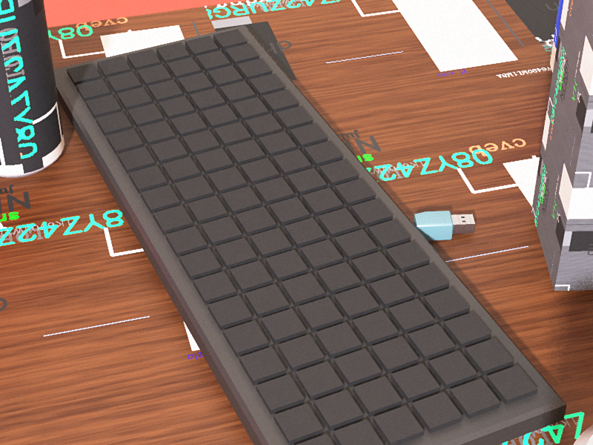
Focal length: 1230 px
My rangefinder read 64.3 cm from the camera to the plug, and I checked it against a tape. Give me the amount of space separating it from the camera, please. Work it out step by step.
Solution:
Depth = 64.3 cm (as stated)
No estimate is needed, so the answer is 64.3 cm.
